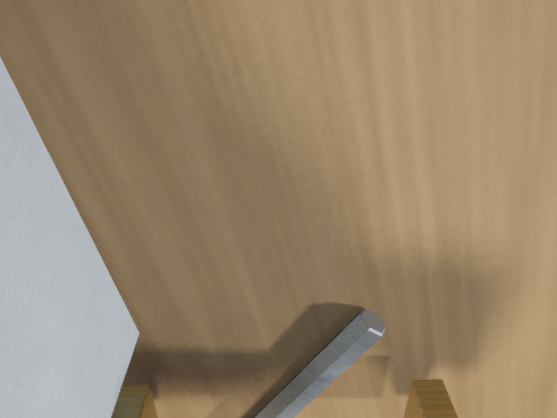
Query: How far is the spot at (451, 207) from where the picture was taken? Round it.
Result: 0.09 m
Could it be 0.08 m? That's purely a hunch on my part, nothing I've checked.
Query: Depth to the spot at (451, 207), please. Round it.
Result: 0.09 m
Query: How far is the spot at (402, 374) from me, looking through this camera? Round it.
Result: 0.12 m
